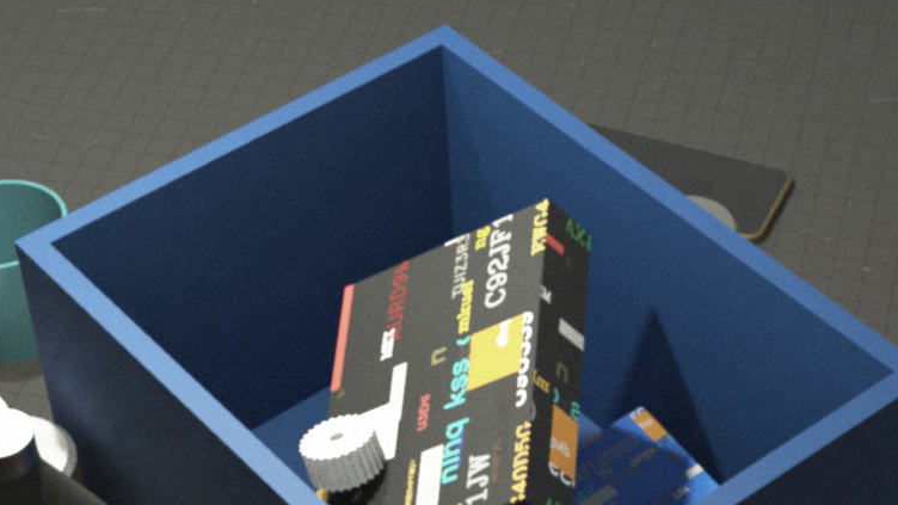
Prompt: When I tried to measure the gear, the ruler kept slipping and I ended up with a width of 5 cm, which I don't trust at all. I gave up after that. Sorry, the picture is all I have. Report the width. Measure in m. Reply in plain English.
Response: It's about 0.04m across.

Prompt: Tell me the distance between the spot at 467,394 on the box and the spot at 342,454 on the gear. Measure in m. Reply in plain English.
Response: 0.07m

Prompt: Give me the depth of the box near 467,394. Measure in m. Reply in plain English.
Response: The camera is 1.3m from the box near 467,394.

